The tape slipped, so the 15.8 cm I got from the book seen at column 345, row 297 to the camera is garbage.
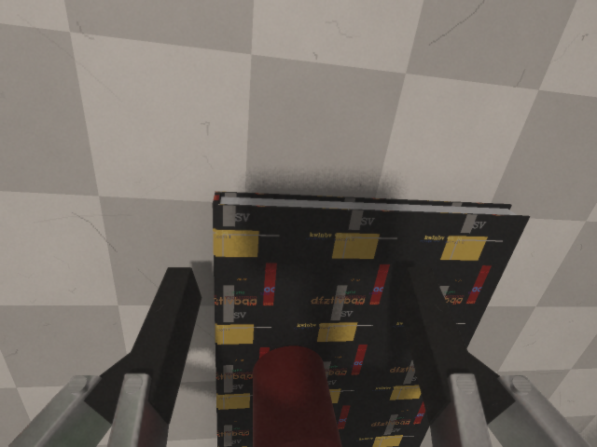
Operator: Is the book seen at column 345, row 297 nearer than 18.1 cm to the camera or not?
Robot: Yes
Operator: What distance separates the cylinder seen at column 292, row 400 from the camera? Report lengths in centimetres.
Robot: The cylinder seen at column 292, row 400 sits about 14.1 cm away.
